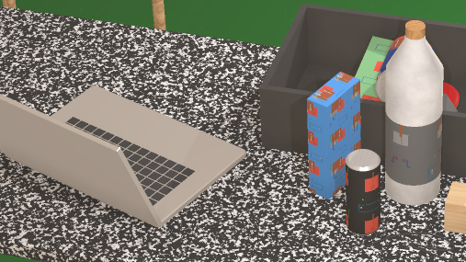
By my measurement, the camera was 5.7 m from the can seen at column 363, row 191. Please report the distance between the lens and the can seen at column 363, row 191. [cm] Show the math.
Distance = 570.0 cm (given)
No estimate is needed, so the answer is 570.0 cm.
